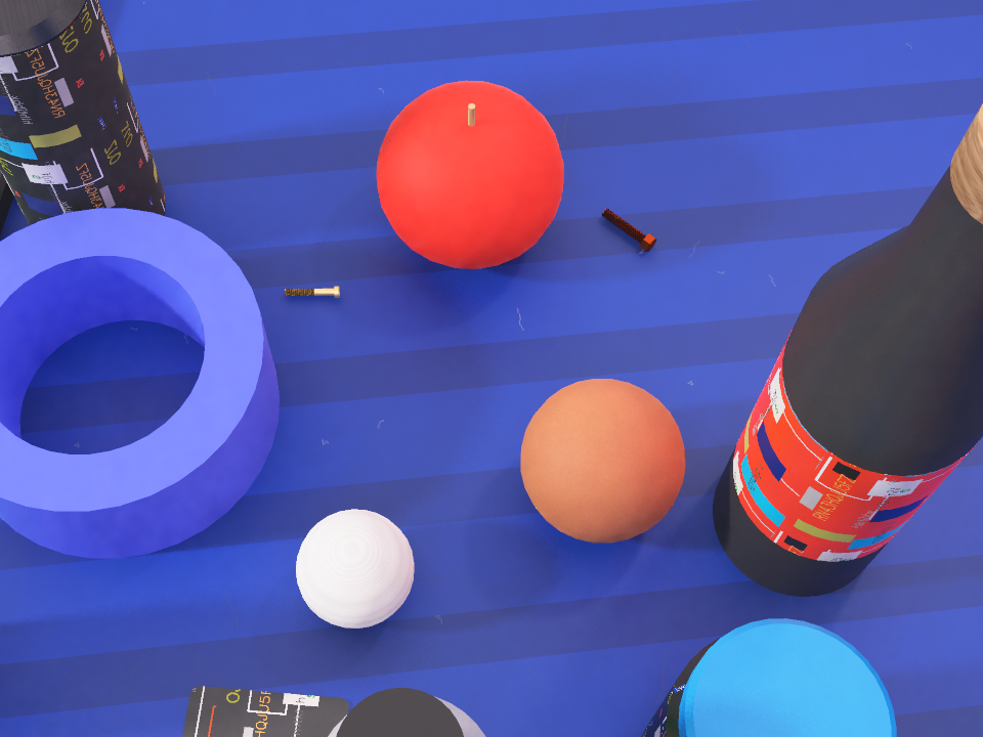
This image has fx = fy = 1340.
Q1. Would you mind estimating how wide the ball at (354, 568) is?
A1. 39 millimetres

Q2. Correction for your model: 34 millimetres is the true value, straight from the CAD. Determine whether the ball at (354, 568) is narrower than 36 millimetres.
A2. Yes

